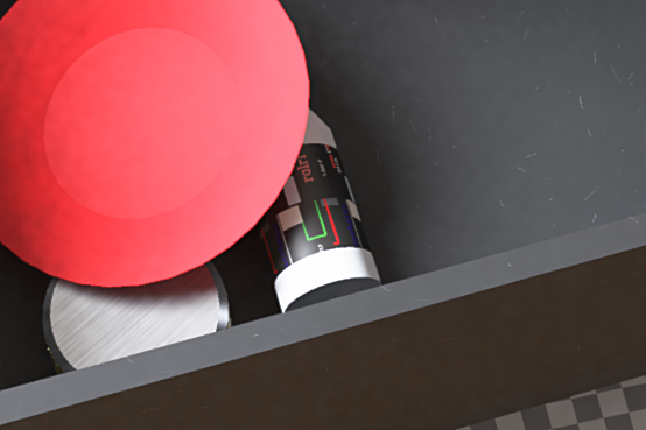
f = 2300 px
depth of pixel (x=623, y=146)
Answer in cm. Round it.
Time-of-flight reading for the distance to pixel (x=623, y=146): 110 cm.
110 cm
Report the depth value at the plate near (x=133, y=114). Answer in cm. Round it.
106 cm
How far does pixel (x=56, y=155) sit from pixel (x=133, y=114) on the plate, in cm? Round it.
4 cm
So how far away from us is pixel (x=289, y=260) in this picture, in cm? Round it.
103 cm
